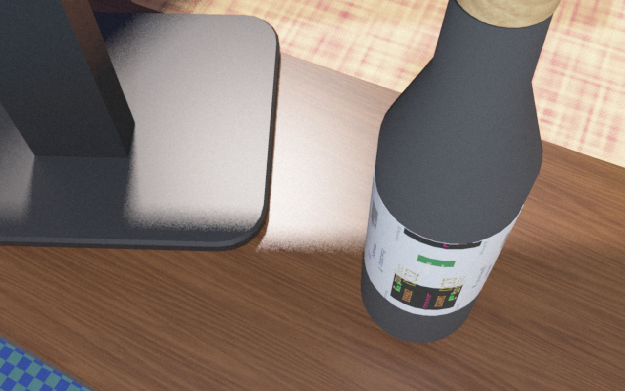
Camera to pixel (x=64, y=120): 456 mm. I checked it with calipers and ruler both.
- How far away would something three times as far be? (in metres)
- That comes to 1.368 m.
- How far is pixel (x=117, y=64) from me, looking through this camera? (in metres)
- The camera is 0.534 m from pixel (x=117, y=64).
